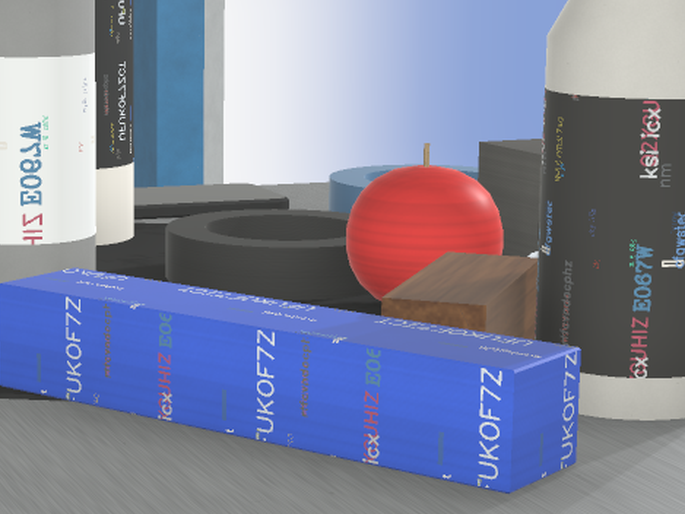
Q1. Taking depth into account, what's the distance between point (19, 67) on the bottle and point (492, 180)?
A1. 0.315 m.

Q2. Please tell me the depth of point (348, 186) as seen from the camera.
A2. 1.087 m.

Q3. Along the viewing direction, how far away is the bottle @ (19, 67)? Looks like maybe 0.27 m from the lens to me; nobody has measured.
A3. 0.776 m.

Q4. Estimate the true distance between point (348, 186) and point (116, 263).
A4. 0.168 m.

